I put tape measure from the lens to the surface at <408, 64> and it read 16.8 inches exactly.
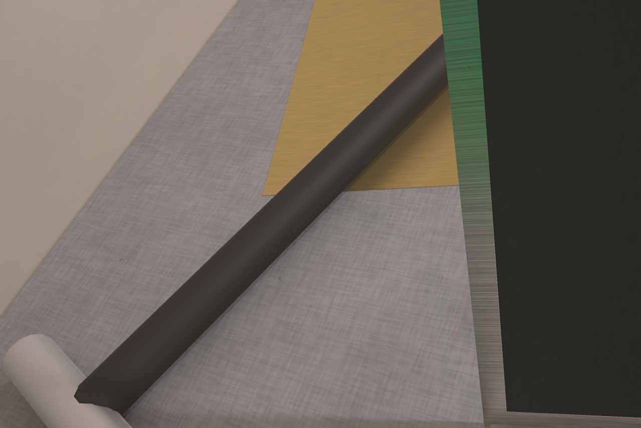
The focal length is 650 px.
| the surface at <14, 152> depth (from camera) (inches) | 17.5 |
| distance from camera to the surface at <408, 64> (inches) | 16.8 |
